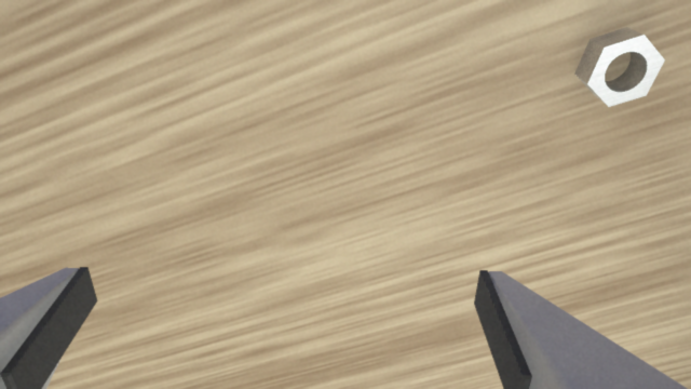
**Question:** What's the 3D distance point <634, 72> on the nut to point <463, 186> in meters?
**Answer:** 0.085

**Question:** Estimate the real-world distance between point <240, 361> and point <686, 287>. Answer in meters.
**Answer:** 0.259

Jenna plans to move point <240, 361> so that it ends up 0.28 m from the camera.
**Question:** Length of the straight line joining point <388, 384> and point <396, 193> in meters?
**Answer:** 0.141

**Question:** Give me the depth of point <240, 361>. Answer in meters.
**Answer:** 0.304

